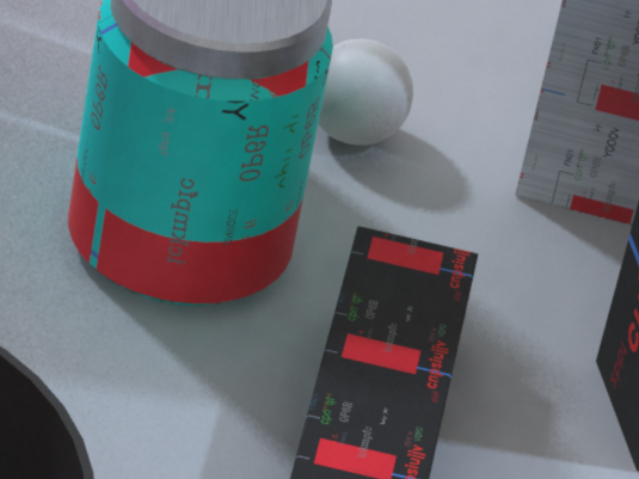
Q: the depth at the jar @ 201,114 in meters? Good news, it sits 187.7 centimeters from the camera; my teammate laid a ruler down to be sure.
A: 1.877 m
